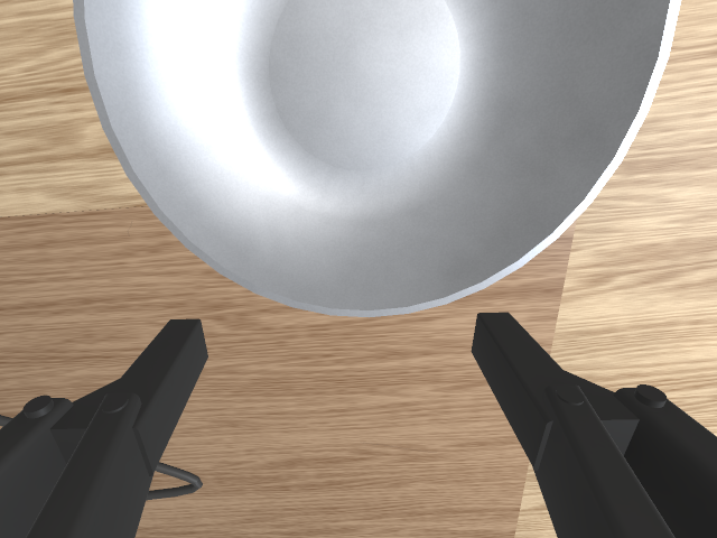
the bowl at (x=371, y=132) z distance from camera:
15 cm
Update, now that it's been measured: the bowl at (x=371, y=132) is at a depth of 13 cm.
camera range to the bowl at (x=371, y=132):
13 cm
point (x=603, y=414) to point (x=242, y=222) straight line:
11 cm
